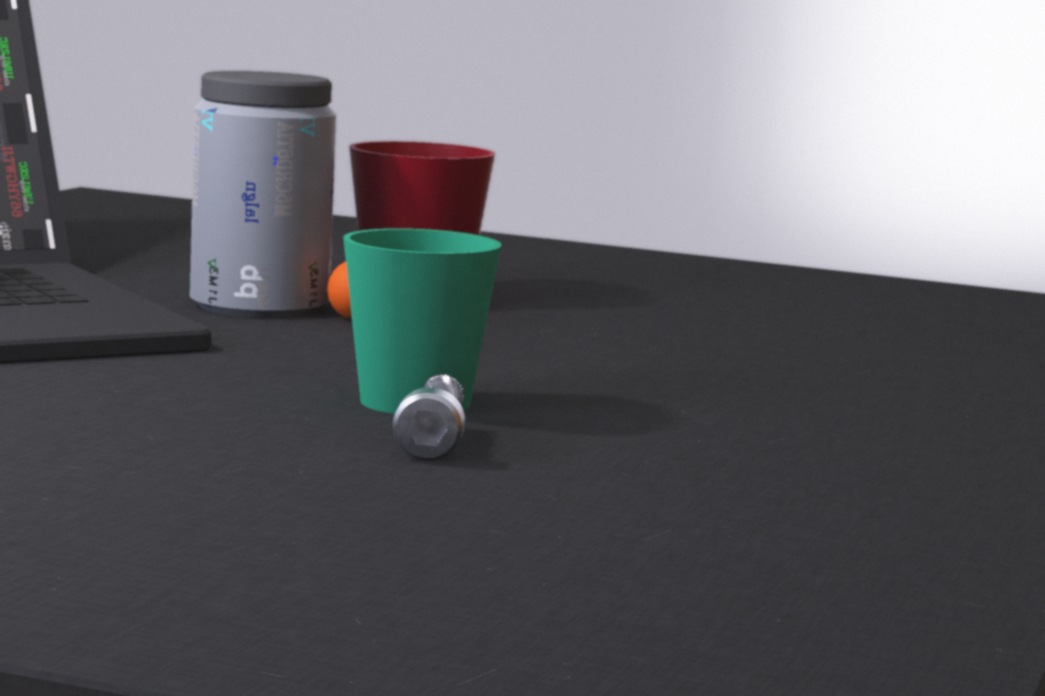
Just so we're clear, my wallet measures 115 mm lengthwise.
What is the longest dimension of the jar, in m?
Approx. 0.141 metres.

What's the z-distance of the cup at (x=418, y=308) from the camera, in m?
Approx. 1.073 metres.

